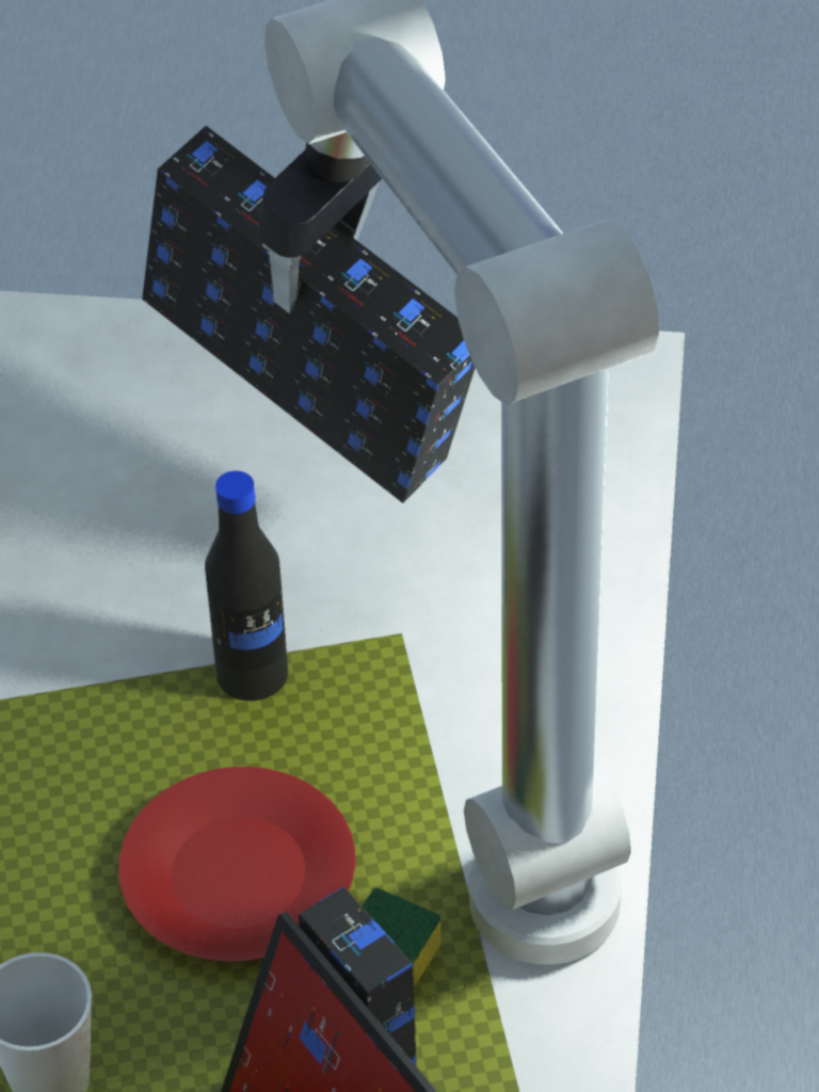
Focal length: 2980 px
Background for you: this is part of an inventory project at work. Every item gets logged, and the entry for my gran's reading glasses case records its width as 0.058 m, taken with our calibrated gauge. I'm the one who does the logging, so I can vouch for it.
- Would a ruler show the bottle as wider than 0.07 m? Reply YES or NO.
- NO.
